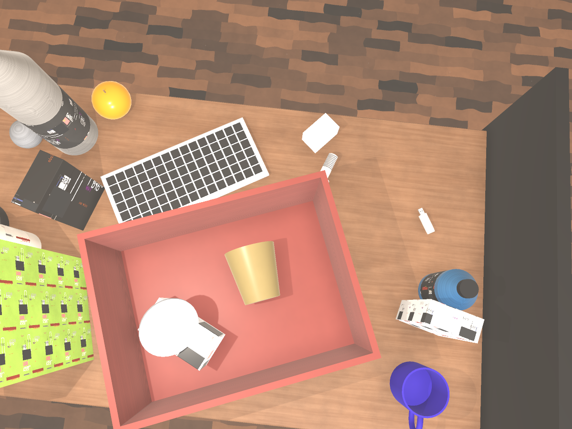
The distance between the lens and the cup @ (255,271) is 77.7 centimetres.
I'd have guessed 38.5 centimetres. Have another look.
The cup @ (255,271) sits 77.7 centimetres from the camera.
